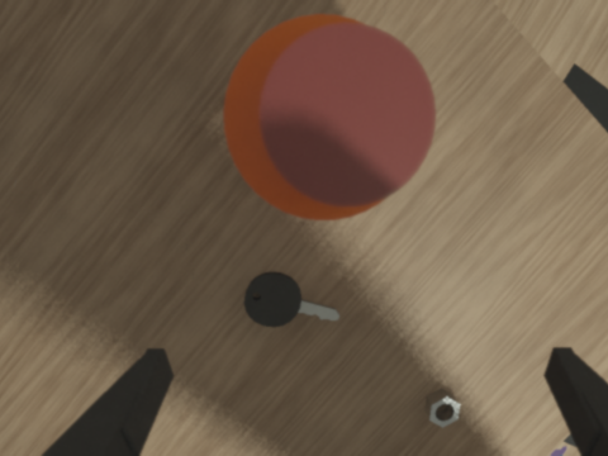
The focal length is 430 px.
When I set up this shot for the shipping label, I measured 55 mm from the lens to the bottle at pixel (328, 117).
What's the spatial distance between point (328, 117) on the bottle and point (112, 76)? 116 mm.
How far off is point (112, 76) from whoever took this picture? 144 mm.
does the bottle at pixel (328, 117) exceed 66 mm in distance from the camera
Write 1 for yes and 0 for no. 0
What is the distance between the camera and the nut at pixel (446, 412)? 177 mm.
